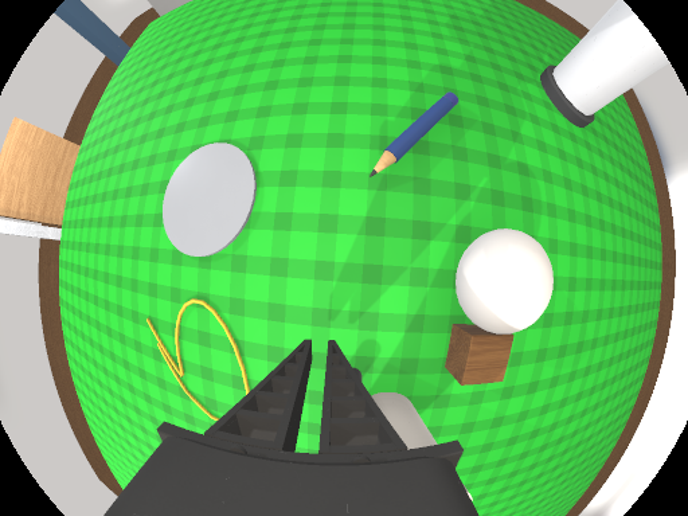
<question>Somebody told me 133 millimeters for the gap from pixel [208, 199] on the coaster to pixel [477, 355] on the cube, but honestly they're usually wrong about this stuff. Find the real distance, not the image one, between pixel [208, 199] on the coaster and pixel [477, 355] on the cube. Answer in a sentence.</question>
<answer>The distance from pixel [208, 199] on the coaster to pixel [477, 355] on the cube is 230 millimeters.</answer>
